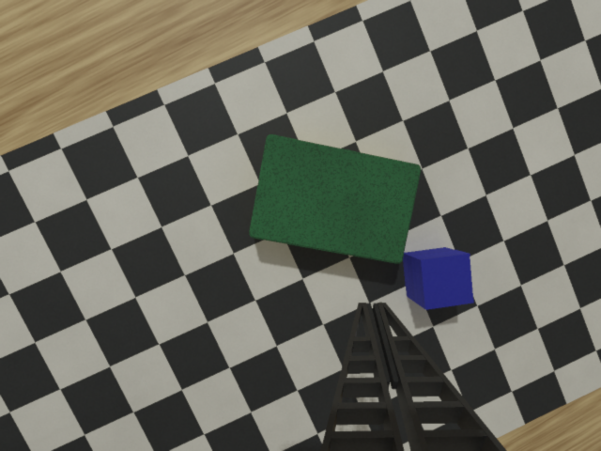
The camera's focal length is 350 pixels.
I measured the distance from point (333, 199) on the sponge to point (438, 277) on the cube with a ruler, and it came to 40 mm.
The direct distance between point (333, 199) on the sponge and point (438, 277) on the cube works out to 40 mm.
